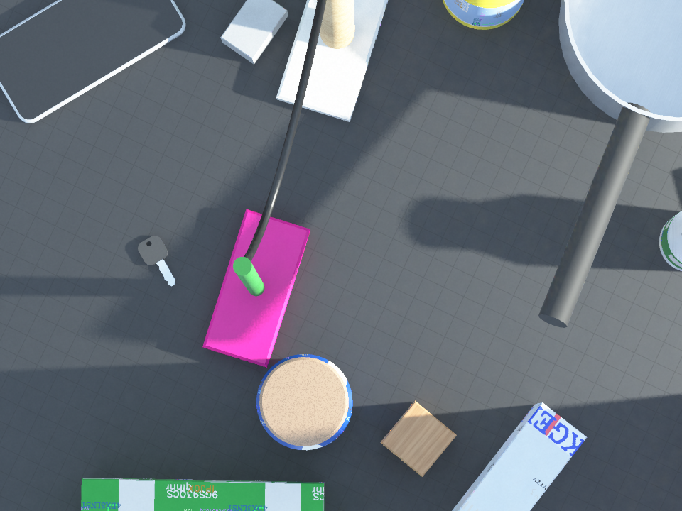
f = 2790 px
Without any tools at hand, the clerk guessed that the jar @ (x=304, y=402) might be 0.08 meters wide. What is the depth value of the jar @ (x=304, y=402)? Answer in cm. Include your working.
True size ~ 6.8 cm
Endpoints: (256, 402), (352, 402)
Size in pixels = 352 - 256 = 96 px
Depth = focal length * true size / size in pixels = 2790 * 6.8 / 96 = 197.6 cm
